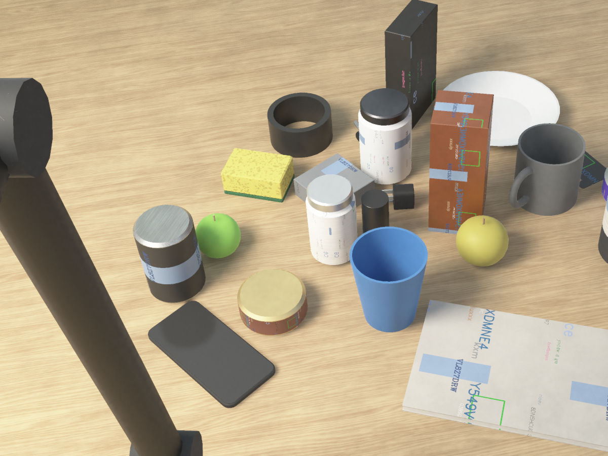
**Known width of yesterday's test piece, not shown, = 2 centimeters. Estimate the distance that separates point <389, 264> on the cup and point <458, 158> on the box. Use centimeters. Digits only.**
15.5

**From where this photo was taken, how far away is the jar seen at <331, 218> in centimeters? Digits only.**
116.7

